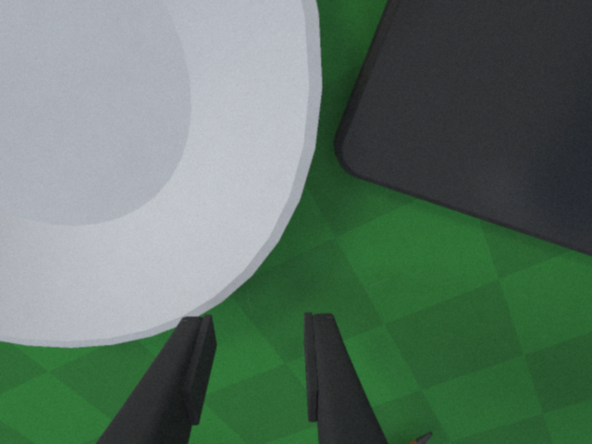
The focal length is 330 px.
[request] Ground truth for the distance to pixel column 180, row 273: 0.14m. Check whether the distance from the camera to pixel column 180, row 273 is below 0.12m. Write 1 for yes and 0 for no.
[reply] 0
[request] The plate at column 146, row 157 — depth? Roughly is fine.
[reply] 0.14m
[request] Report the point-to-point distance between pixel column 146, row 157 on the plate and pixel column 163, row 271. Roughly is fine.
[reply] 0.05m
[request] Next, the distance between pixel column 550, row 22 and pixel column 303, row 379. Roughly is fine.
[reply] 0.2m
